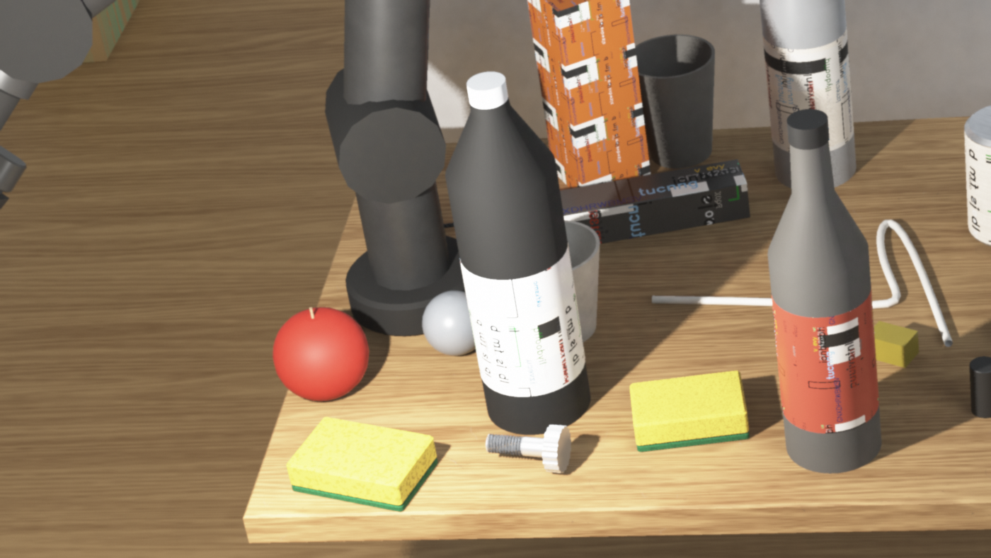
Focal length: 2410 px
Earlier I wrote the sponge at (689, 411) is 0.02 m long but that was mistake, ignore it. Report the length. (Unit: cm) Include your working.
Depth ≈ 194.6 cm
Opposite edges: (633, 418), (745, 404)
Size in pixels = √((745 − 633)² + (418 − 404)²) = 113 px
True size = depth × size in pixels / focal length = 194.6 × 113 / 2410 = 9.1 cm
